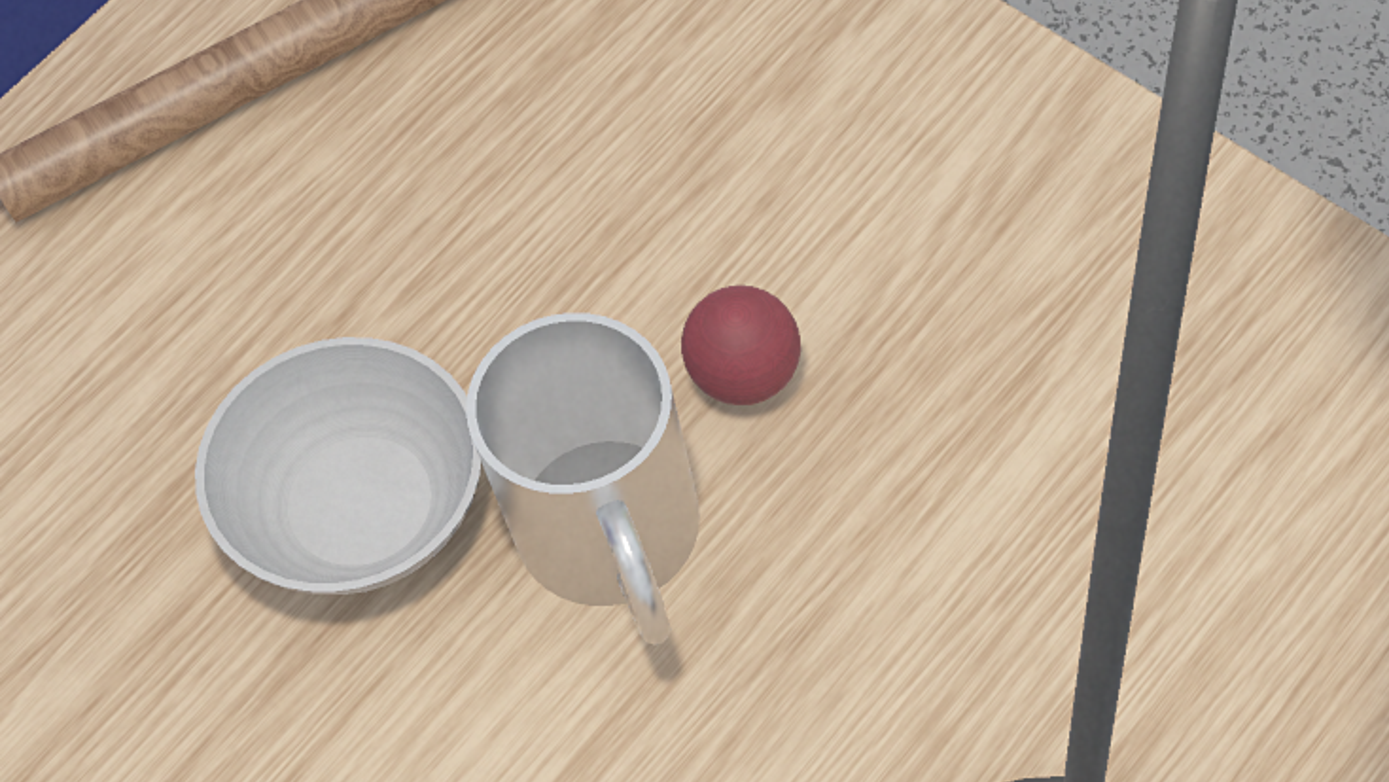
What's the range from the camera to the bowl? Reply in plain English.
Looks like 855 mm.
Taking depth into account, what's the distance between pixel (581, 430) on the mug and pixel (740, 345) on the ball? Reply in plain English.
Looks like 66 mm.
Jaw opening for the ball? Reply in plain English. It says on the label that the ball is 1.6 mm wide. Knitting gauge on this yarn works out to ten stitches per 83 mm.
1.6 mm can't be right. It looks like about 41 mm.
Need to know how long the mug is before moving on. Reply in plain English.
That's around 105 mm.
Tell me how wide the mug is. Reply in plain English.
I'd say 63 mm.
